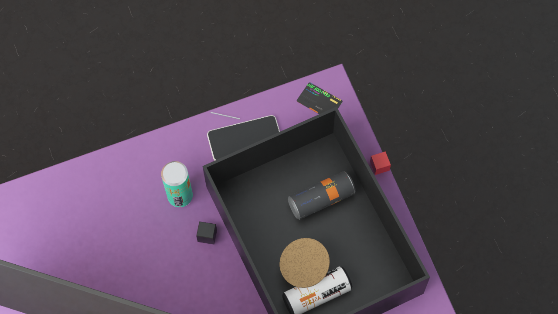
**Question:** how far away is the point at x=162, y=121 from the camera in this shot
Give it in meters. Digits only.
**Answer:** 3.47

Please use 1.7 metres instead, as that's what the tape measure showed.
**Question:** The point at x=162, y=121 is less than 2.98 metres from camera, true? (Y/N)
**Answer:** Y

